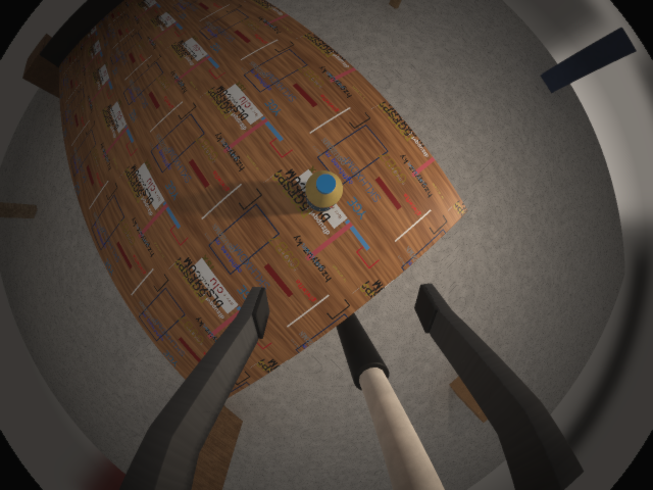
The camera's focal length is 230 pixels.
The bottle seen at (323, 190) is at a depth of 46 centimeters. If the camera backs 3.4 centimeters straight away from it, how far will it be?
49.4 centimeters.
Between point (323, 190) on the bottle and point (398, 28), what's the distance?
270.6 centimeters.
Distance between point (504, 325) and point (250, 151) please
279 centimeters.
